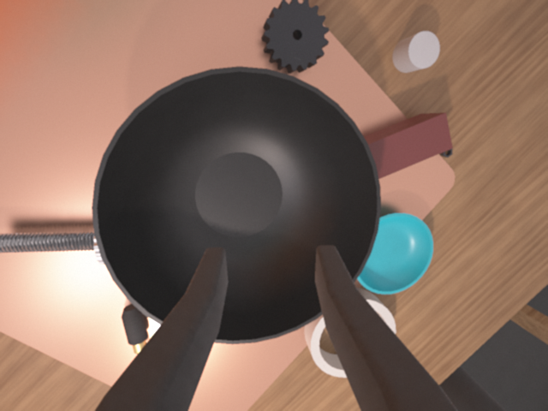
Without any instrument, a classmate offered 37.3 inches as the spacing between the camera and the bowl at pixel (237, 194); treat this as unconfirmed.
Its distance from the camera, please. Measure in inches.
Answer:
Approximately 11.4 inches.
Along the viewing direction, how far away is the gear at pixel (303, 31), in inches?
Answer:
About 9.9 inches from the camera.
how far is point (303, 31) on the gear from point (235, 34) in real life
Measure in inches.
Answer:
They're about 2.2 inches apart.
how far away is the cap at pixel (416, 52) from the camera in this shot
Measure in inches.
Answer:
Maybe 10.4 inches.
